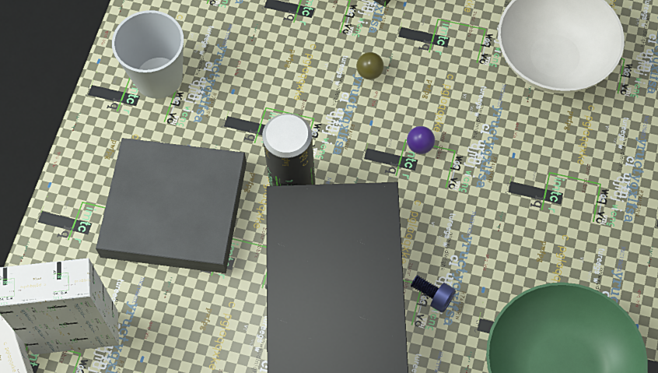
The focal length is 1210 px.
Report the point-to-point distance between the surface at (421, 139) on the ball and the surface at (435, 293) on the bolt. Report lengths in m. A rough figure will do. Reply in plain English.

The Euclidean distance from the surface at (421, 139) on the ball to the surface at (435, 293) on the bolt measures 0.2 m.

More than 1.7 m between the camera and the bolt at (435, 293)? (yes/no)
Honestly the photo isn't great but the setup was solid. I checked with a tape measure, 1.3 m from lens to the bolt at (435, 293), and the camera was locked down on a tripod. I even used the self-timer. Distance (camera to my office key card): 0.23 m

no

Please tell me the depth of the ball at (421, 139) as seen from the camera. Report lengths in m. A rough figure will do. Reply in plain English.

The z-distance from the camera to the ball at (421, 139) is 1.4 m.

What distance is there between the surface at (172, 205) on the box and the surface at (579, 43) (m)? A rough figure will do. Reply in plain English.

The 3D distance between the surface at (172, 205) on the box and the surface at (579, 43) comes to 0.5 m.

